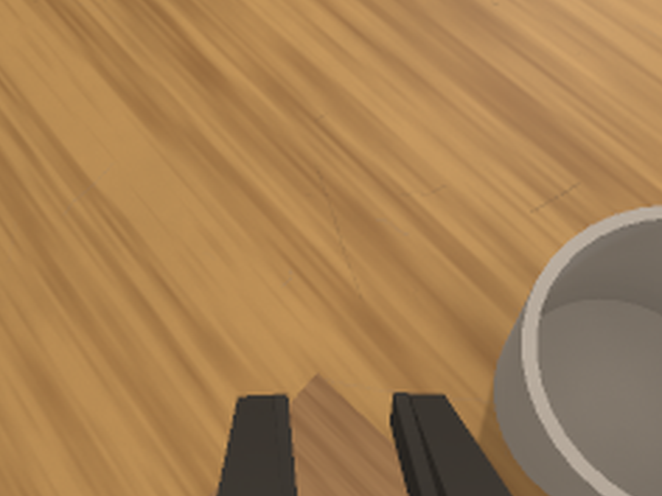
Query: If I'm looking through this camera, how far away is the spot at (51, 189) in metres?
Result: 0.288 m
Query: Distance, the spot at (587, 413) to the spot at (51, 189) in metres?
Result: 0.208 m
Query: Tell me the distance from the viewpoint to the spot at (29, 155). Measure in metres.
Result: 0.293 m
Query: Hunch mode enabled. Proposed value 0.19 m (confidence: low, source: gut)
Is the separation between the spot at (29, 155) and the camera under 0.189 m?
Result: no
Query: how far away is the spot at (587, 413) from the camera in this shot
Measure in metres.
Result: 0.238 m
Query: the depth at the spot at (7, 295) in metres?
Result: 0.276 m
